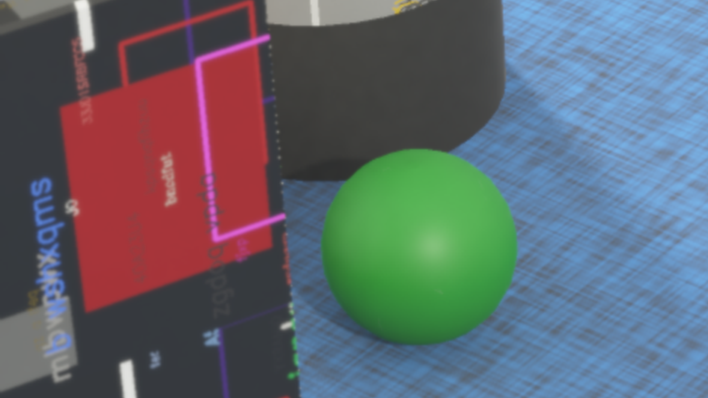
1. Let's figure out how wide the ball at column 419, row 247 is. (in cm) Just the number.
3.9
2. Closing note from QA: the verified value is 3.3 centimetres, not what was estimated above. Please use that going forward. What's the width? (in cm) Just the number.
3.3
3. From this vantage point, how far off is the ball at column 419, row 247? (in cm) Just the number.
67.5
